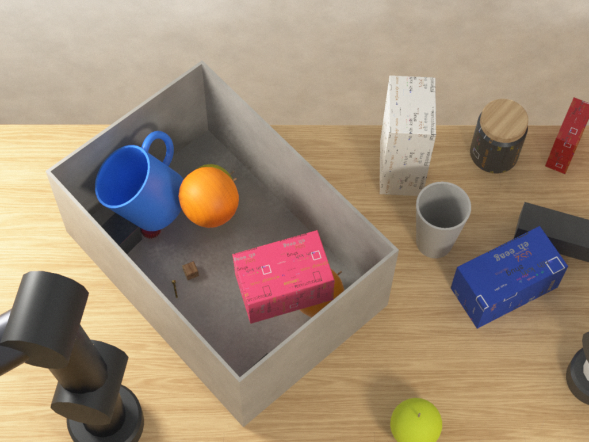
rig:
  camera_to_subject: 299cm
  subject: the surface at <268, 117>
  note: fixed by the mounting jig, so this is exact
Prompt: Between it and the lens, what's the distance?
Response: 299cm

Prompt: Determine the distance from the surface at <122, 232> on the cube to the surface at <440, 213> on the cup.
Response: 55cm

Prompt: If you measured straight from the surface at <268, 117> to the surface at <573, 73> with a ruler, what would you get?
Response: 75cm

